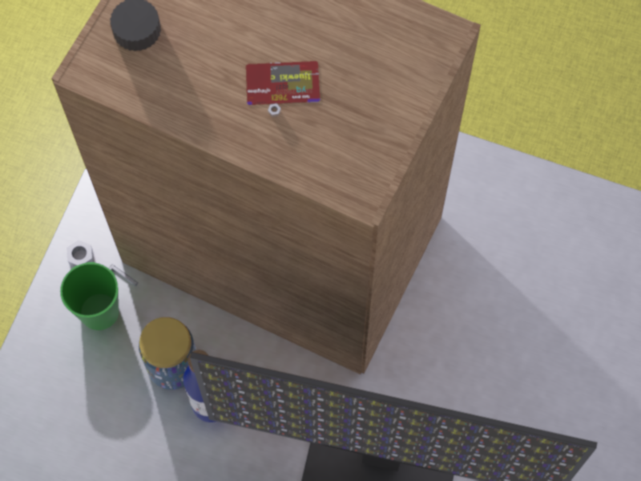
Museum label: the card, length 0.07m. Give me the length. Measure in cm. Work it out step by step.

Actual size = 7.0 cm (from the question)
Answer: 7.0 cm
